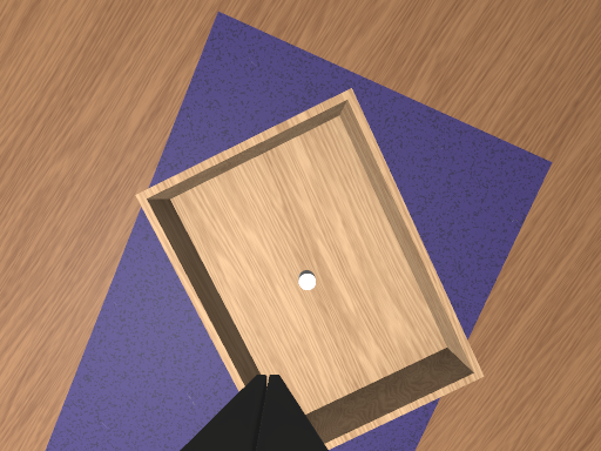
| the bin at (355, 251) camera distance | 32 centimeters |
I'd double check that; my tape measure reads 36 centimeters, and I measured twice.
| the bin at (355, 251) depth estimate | 36 centimeters |
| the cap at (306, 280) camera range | 34 centimeters |
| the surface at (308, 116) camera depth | 29 centimeters |
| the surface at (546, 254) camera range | 37 centimeters |
